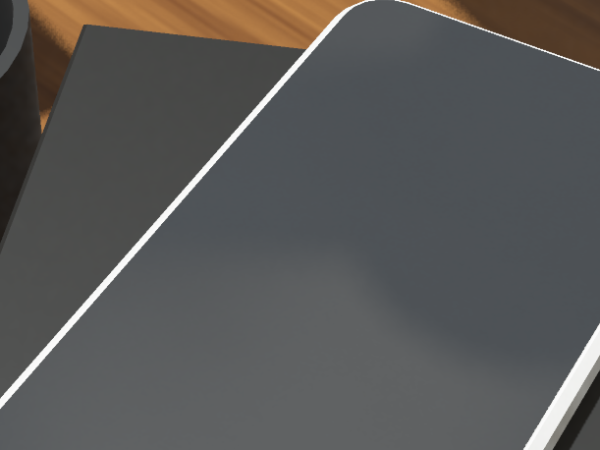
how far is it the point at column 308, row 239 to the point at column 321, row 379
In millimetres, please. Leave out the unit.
28
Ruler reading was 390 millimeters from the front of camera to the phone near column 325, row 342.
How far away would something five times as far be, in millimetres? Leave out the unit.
1950
